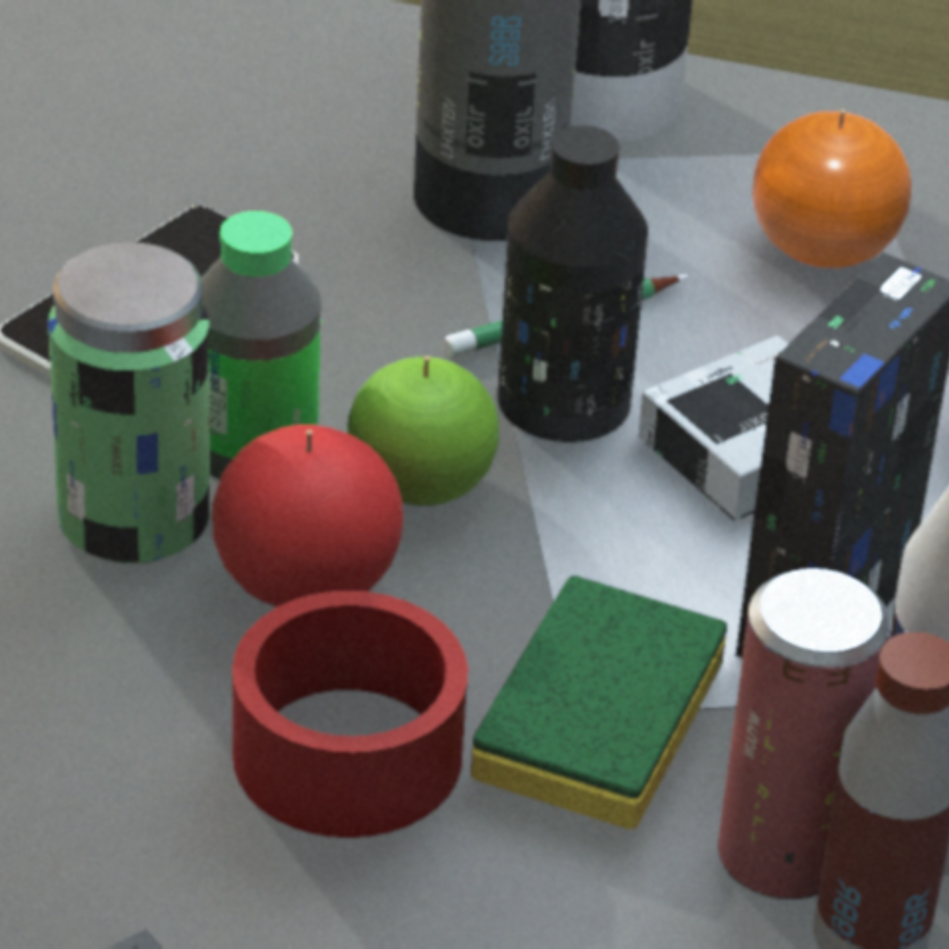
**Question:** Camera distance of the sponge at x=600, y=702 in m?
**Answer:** The distance between the lens and the sponge at x=600, y=702 is 1.32m.

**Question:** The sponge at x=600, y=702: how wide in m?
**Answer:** Edge to edge, the sponge at x=600, y=702 spans 0.08m.

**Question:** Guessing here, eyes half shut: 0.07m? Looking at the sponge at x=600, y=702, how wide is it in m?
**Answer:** Width-wise, the sponge at x=600, y=702 comes in at 0.08m.

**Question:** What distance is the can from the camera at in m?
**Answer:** Seen from the camera, the can lies at a depth of 1.22m.

